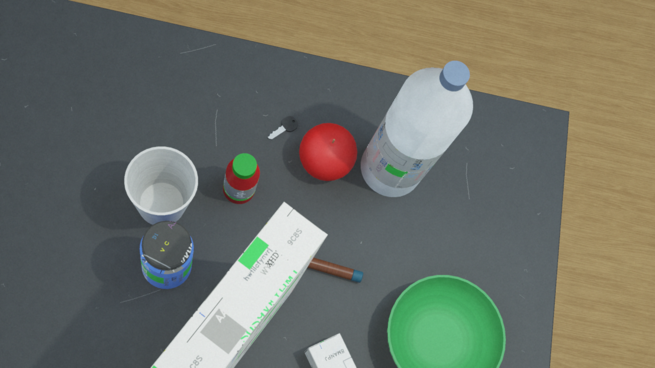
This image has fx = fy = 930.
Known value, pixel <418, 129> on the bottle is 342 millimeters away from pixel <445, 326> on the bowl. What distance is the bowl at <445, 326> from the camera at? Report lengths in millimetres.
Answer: about 1365 millimeters
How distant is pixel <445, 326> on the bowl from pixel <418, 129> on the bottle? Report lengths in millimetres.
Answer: 342 millimeters
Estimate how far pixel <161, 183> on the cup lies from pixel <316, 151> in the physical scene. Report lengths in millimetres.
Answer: about 235 millimeters
